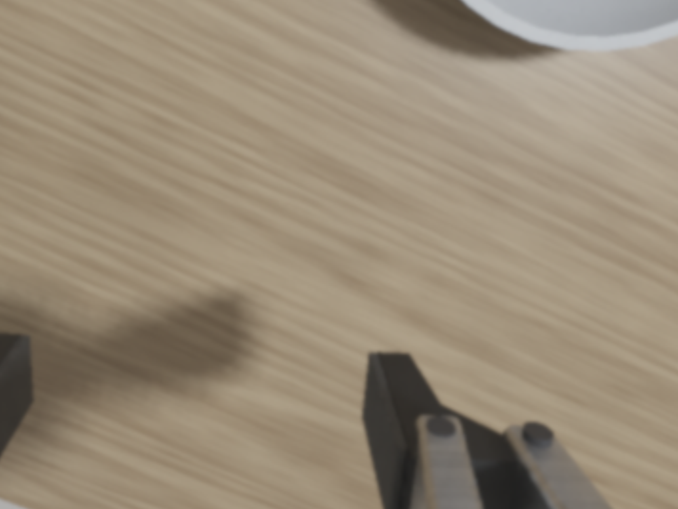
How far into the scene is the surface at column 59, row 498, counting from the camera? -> In camera coordinates, the surface at column 59, row 498 has a depth of 19.7 cm.
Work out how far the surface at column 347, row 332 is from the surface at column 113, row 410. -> The Euclidean distance from the surface at column 347, row 332 to the surface at column 113, row 410 measures 7.5 cm.
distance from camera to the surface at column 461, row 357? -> The surface at column 461, row 357 is at a depth of 19.5 cm.
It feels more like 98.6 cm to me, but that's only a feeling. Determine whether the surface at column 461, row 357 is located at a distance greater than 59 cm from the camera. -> no
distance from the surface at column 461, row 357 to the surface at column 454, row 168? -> The segment joining the surface at column 461, row 357 and the surface at column 454, row 168 has a length of 5.8 cm.
